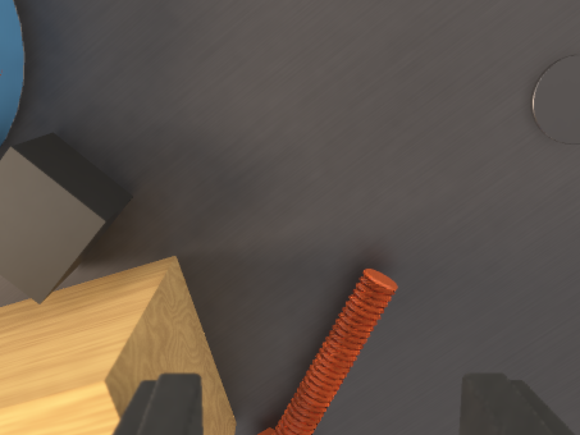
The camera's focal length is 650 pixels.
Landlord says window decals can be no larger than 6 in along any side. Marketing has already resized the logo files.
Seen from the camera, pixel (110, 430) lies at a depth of 4.4 in.
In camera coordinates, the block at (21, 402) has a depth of 4.3 in.
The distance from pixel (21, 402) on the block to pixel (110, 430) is 0.6 in.
